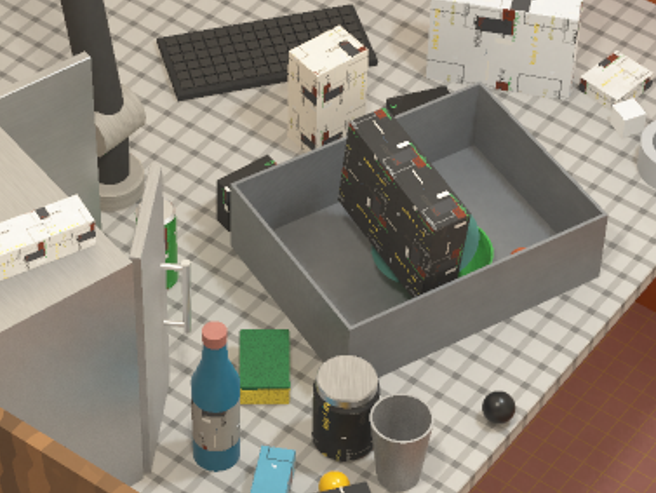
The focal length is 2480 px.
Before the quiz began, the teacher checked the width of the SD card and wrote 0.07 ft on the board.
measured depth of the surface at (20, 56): 11.9 ft
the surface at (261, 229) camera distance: 10.6 ft
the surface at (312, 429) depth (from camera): 10.2 ft
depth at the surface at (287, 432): 10.3 ft
